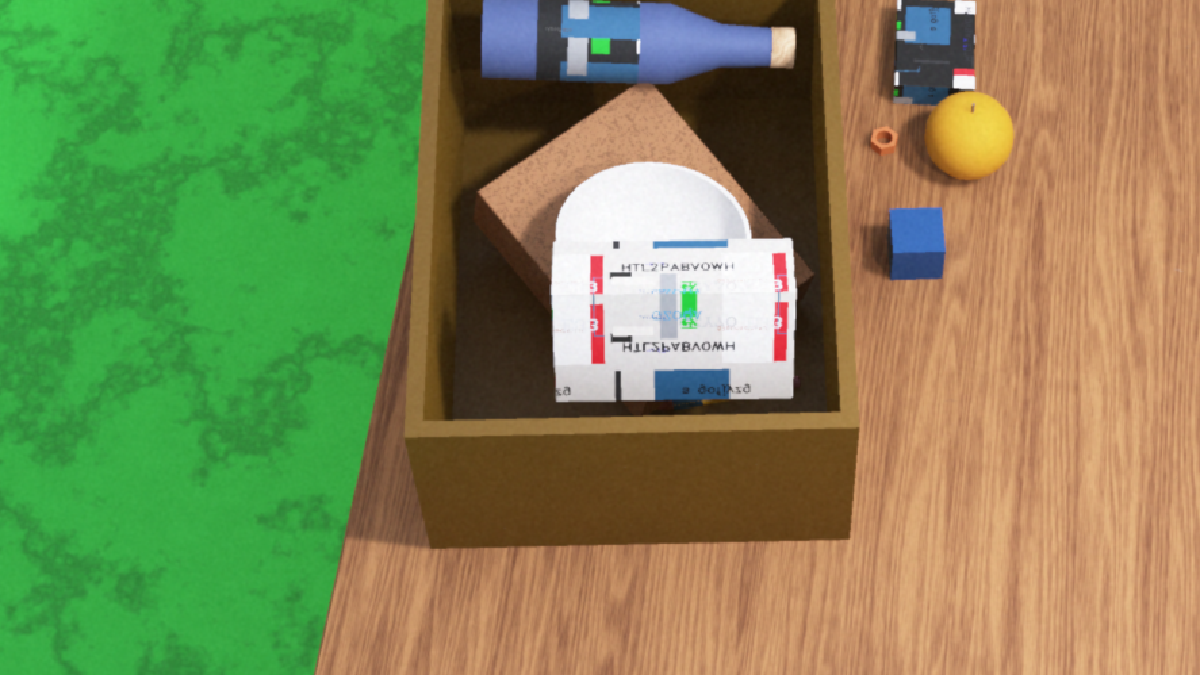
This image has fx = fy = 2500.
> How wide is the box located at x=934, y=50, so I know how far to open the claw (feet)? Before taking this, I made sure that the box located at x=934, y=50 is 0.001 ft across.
It looks closer to 0.2 ft, so I'd double-check that 0.001 ft.
